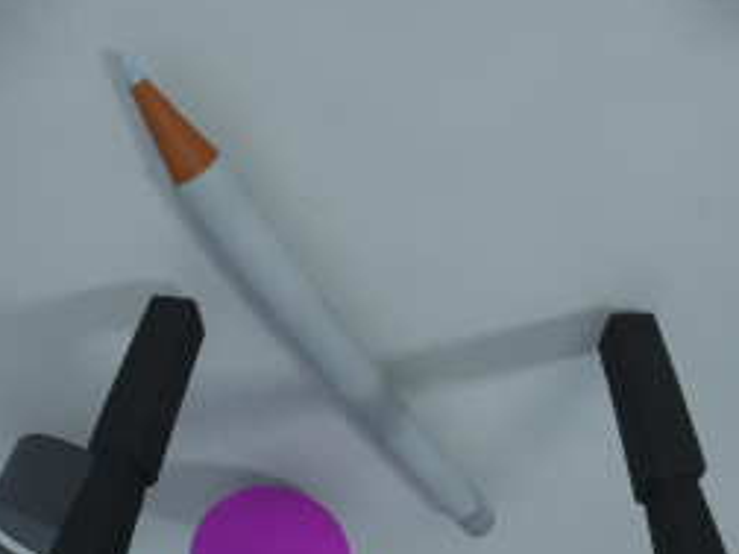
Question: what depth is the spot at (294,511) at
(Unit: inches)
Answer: ~5.4 inches

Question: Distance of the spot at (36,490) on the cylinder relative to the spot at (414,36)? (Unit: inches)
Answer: ~6.2 inches

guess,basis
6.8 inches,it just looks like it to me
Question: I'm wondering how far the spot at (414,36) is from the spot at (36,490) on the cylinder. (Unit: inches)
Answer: ~6.2 inches

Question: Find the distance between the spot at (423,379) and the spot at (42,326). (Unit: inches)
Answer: ~3.5 inches

